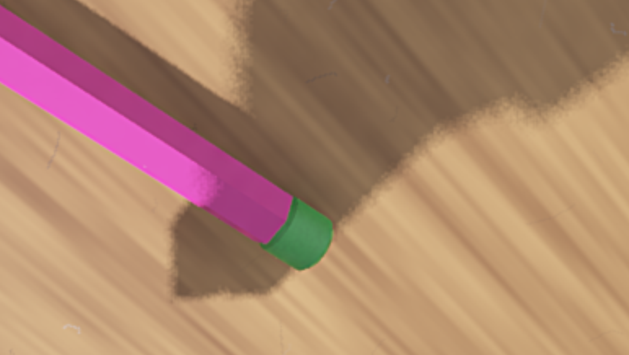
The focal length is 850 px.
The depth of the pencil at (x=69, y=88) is 12.1 cm.
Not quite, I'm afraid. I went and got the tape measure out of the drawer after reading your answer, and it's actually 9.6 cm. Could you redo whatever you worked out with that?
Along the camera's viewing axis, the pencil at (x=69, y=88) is 9.6 cm out.
